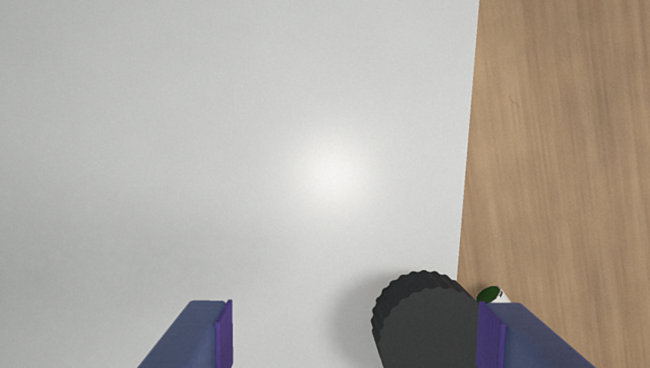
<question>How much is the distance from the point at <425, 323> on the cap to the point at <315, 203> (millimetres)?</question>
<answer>That's roughly 77 mm.</answer>
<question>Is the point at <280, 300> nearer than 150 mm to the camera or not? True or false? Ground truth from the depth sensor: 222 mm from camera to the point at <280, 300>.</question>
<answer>False</answer>
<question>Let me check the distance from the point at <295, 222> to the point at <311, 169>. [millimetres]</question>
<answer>28 mm</answer>
